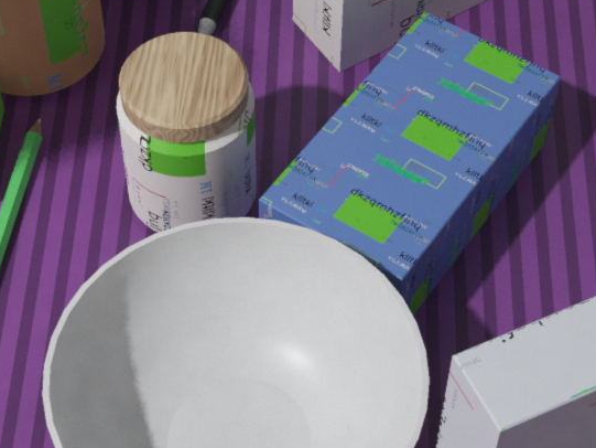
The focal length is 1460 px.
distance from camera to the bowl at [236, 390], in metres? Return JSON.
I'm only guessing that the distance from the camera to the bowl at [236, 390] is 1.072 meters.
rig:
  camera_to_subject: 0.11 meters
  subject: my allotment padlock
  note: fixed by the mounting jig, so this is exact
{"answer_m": 0.76}

